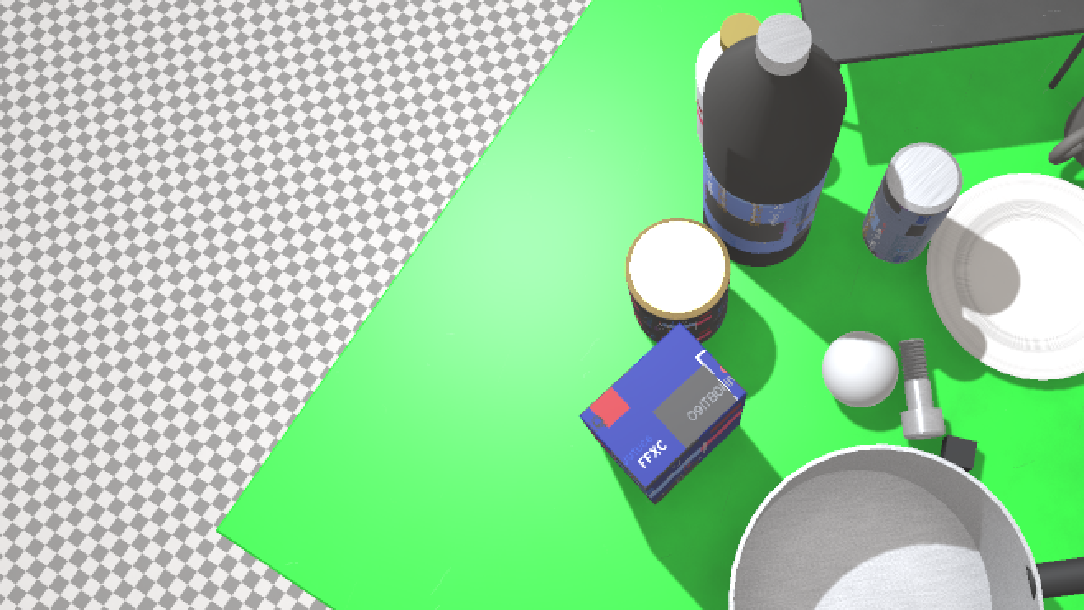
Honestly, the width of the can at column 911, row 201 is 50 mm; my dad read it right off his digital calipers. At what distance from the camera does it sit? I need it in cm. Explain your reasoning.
Actual size ~ 5.0 cm (your figure)
Opposite edges: (878, 186), (943, 219)
Size in pixels = sqrt((943 - 878)**2 + (219 - 186)**2) = 73 px
Focal length ~ 1130 px
Distance = focal length * actual size / size in pixels = 1130 * 5.0 / 73 = 77.4 cm
